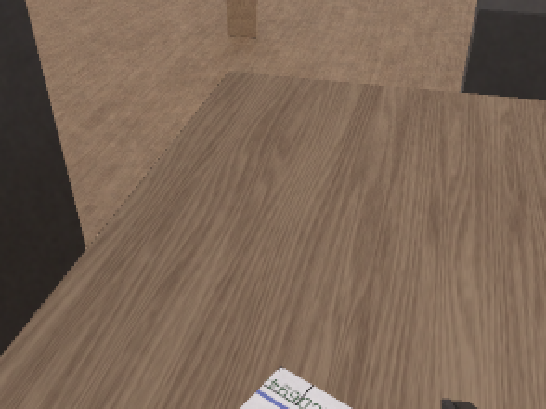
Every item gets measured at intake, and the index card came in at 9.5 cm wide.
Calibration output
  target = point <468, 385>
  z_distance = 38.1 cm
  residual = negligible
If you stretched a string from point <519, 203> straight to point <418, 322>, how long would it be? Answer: Approximately 18.6 cm.
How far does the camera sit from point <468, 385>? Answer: 38.1 cm.
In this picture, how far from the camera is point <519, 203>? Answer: Approximately 54.7 cm.
